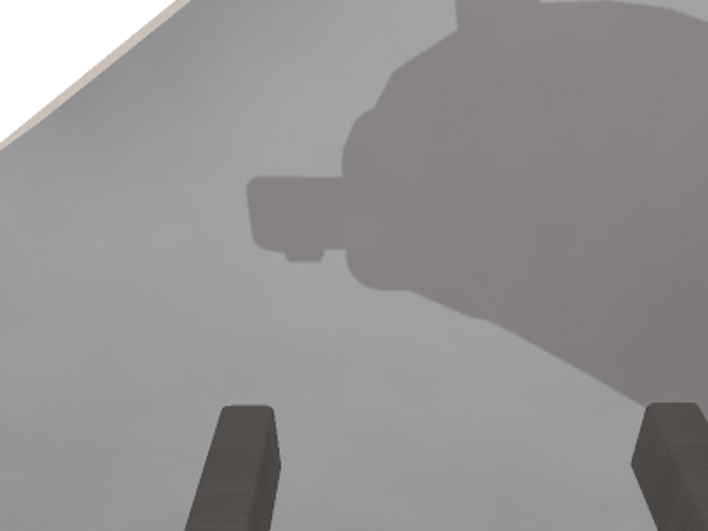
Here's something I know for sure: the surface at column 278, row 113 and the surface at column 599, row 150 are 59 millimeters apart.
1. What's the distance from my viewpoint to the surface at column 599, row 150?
The distance between the lens and the surface at column 599, row 150 is 117 millimeters.
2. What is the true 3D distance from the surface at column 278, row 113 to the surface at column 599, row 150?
In the real scene, the surface at column 278, row 113 and the surface at column 599, row 150 are separated by 59 millimeters, point to point.
